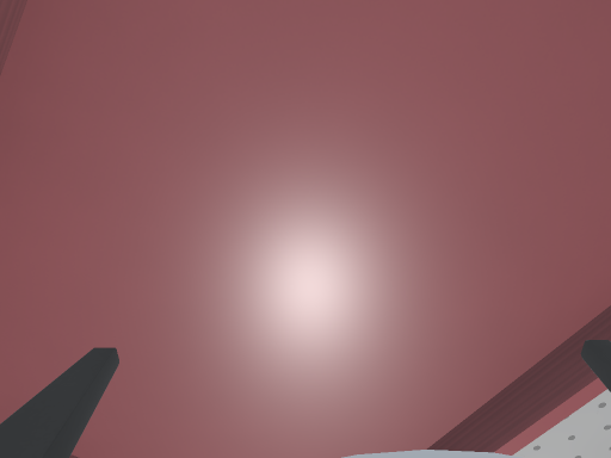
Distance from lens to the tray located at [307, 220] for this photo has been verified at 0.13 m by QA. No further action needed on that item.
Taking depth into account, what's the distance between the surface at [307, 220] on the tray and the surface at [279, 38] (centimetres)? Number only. 5.3
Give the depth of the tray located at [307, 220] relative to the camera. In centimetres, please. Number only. 13
